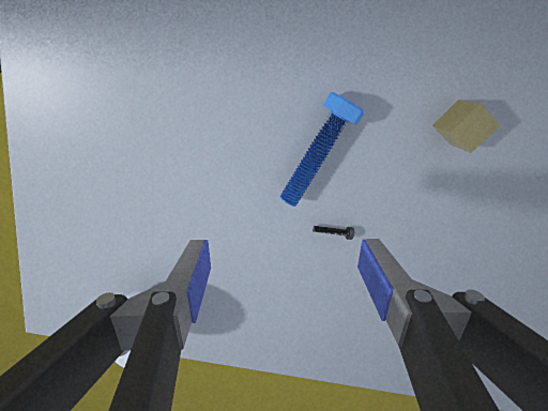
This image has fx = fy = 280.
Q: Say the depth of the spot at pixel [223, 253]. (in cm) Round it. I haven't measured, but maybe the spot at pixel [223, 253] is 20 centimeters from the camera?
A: 26
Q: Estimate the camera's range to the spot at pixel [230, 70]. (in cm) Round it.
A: 19
